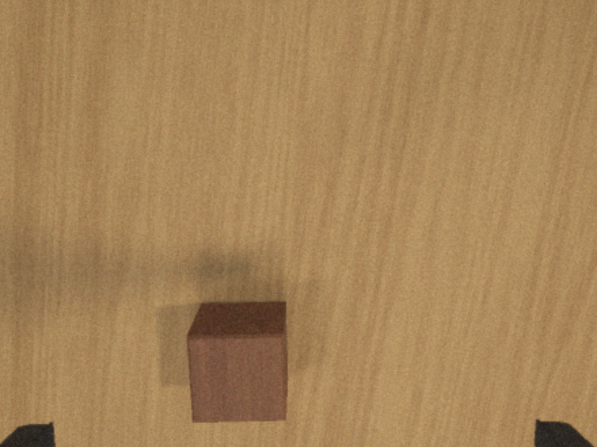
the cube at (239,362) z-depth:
0.213 m
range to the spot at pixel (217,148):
0.231 m
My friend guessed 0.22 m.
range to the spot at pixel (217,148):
0.231 m
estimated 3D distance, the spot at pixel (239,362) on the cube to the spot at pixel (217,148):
0.081 m
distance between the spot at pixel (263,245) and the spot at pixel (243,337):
0.043 m
